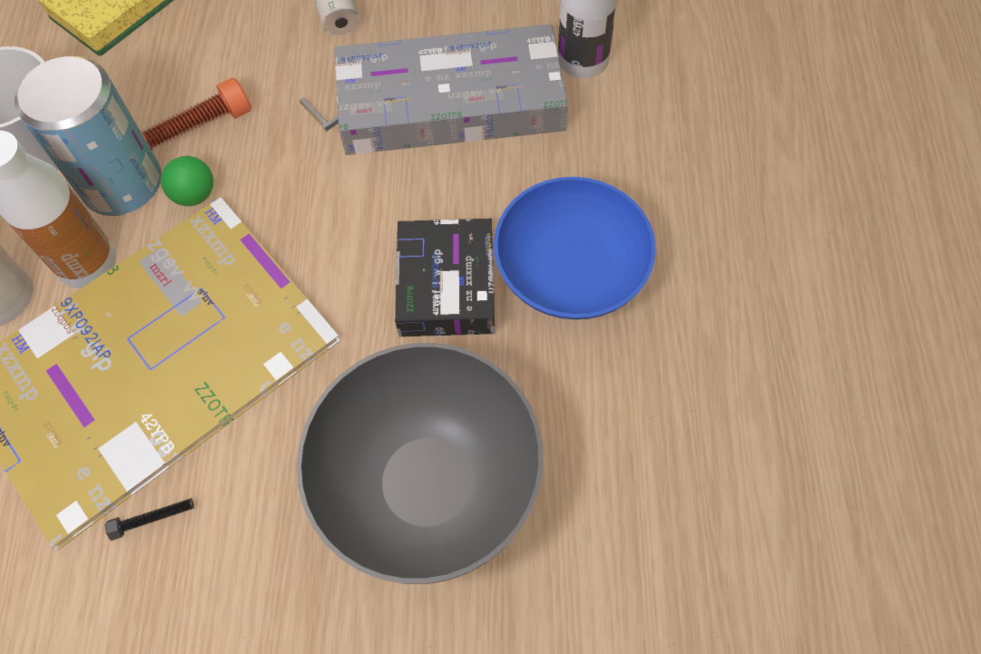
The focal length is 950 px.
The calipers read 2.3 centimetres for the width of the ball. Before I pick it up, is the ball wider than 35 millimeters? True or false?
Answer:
False
